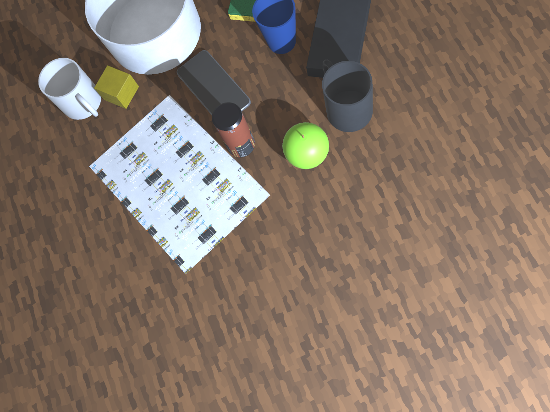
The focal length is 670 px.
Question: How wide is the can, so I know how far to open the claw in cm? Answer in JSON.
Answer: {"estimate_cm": 5.1}

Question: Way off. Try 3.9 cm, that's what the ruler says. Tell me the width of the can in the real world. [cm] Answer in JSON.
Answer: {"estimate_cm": 3.9}

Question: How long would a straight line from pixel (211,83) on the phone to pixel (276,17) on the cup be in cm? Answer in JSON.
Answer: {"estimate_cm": 13.6}

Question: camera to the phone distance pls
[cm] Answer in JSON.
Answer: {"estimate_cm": 100.6}

